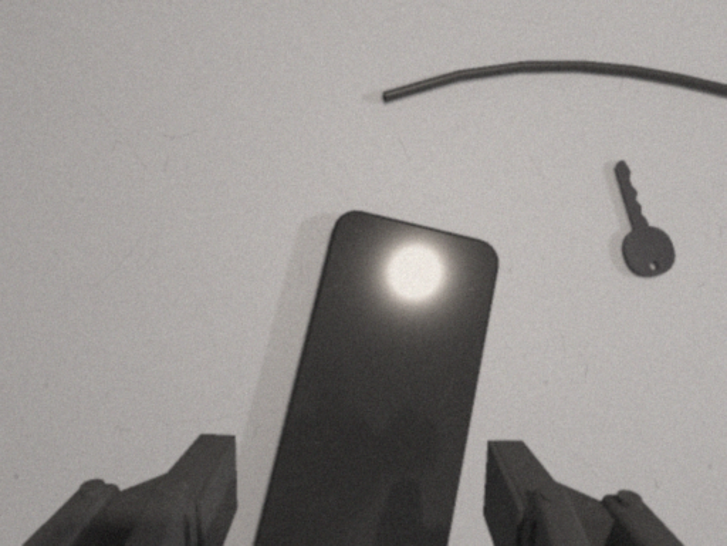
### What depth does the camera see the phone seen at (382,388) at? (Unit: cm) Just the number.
22

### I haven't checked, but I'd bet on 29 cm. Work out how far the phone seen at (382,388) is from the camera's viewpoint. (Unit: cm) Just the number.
22

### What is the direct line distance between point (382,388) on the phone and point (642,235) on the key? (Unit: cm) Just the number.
13

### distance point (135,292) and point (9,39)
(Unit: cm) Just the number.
13

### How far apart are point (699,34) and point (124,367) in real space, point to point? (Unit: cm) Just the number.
31

